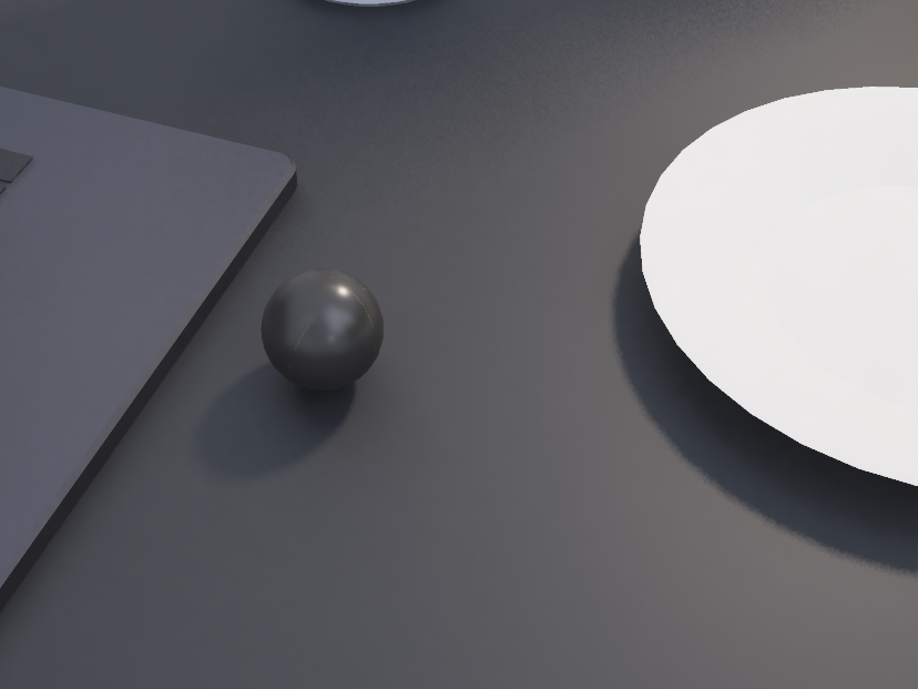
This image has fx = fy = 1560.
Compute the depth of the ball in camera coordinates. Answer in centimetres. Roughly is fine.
49
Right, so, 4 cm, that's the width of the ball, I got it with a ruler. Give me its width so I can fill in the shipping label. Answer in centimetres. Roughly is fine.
4
